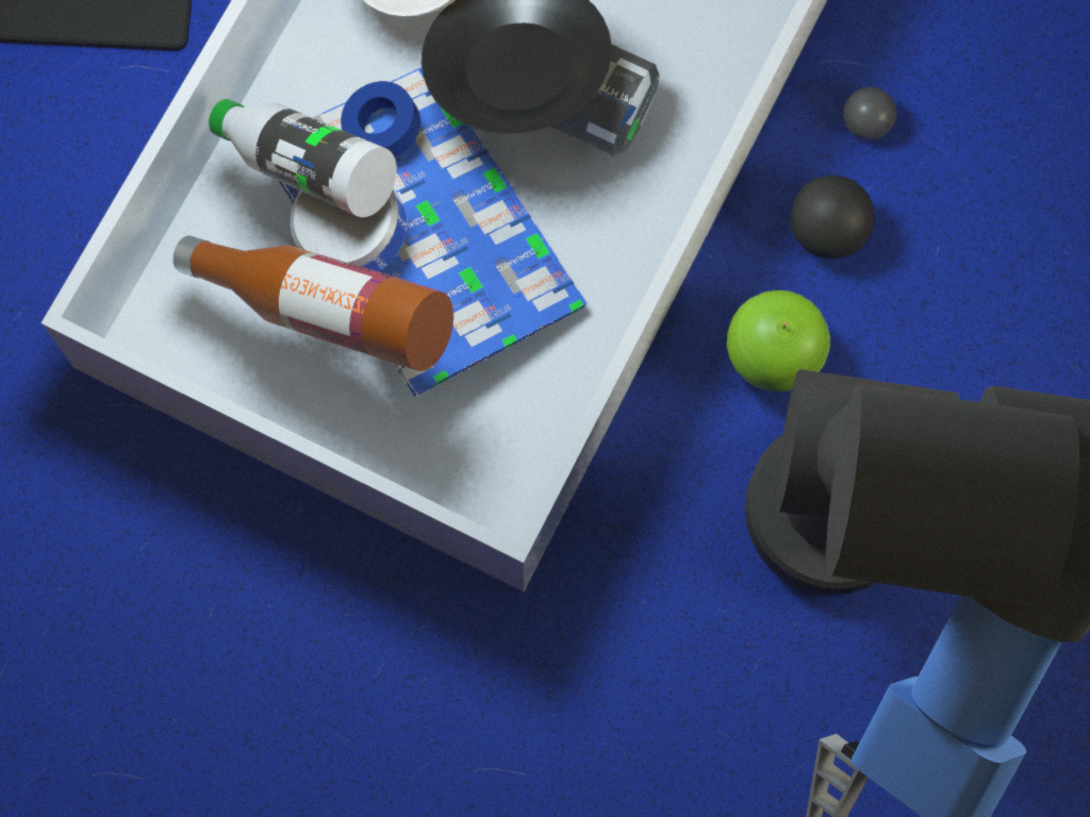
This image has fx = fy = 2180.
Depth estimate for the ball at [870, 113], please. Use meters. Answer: It's roughly 1.75m from the lens.
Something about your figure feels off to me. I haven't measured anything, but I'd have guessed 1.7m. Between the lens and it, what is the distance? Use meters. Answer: Roughly 1.75m.
